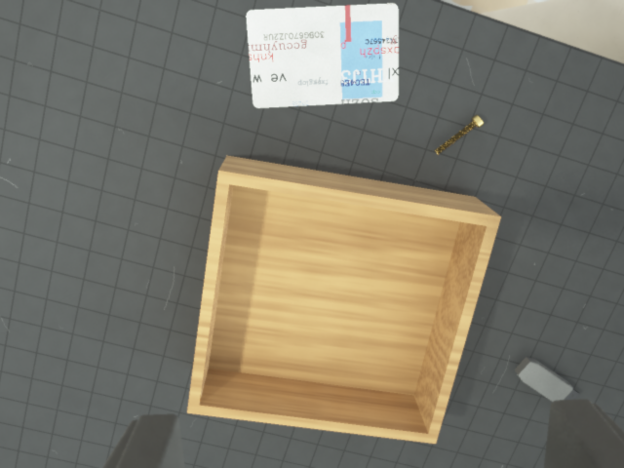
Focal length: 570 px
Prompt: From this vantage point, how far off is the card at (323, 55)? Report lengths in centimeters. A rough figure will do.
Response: ~33 cm

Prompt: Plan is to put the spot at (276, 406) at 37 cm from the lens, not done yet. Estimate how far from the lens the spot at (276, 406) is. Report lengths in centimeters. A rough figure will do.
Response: ~36 cm

